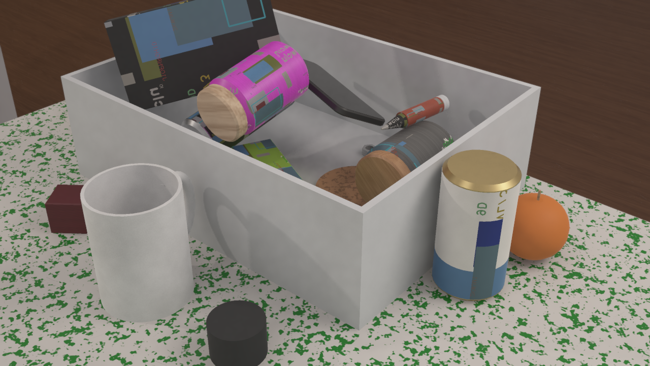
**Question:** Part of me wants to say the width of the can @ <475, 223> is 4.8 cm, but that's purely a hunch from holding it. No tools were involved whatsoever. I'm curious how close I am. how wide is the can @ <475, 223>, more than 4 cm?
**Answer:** yes

